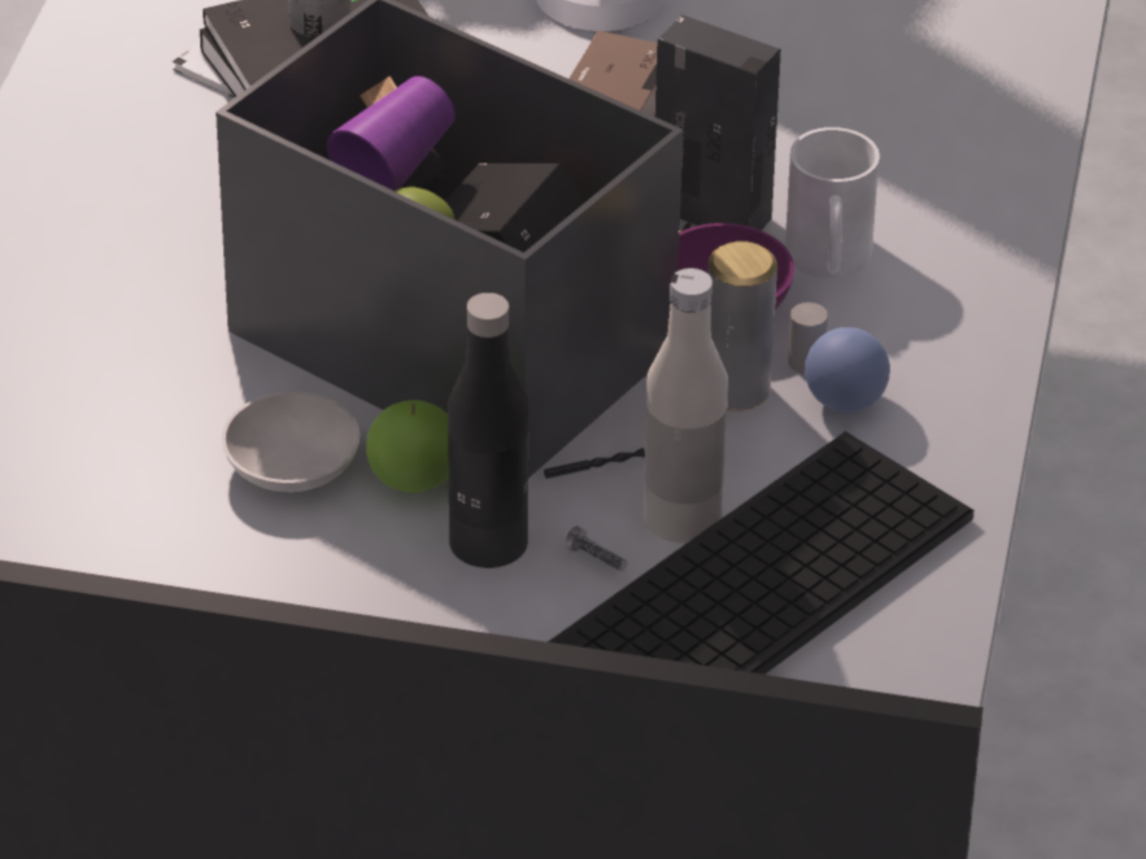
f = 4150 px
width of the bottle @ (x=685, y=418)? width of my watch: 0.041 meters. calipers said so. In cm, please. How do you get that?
Distance ≈ 306.9 cm
Opposite edges: (646, 404), (725, 407)
Size in pixels = √((725 - 646)² + (407 - 404)²) = 79 px
True size = distance × size in pixels / focal length = 306.9 × 79 / 4150 = 5.8 cm
